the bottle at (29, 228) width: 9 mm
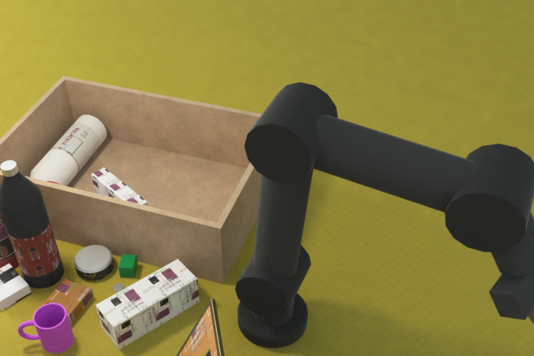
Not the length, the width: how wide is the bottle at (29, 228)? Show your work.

9 mm can't be right, so I'll go by the picture.
Distance from the camera ≈ 136.6 cm
Opposite edges: (7, 230), (48, 217)
Apparent span = √((48 - 7)² + (230 - 217)²) = 43 px
Focal length ≈ 670 px
True span = distance from the camera · apparent span / focal length = 136.6 · 43 / 670 = 8.8 cm
